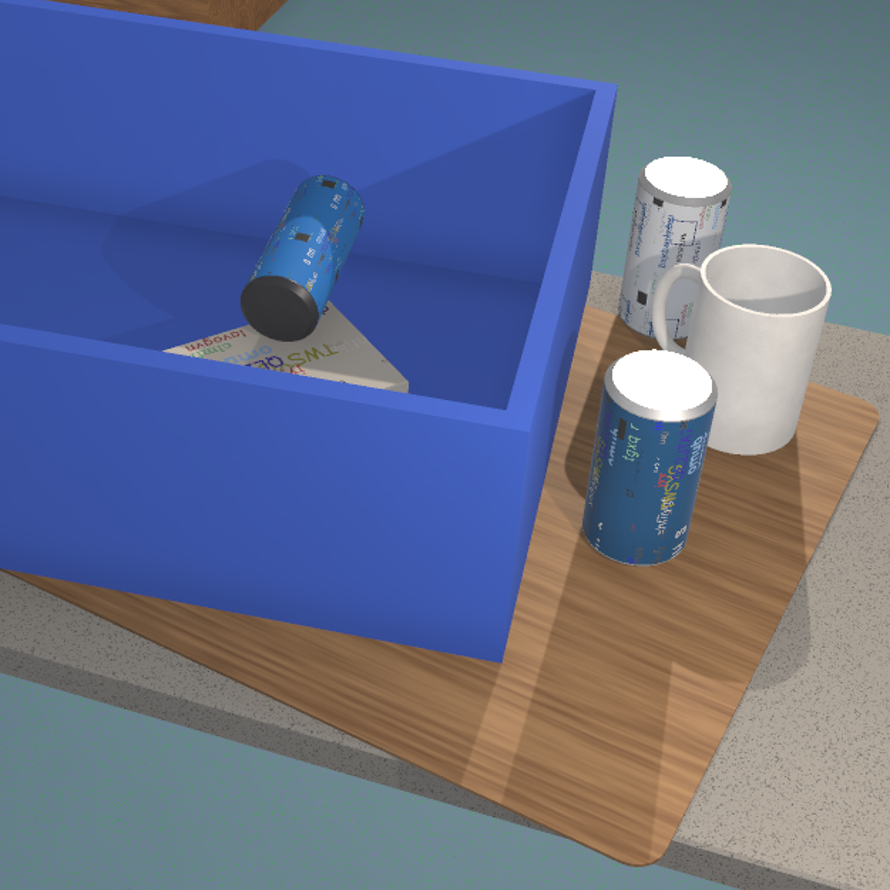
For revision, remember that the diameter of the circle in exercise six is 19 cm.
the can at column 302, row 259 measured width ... 5 cm
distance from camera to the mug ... 95 cm
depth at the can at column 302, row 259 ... 97 cm
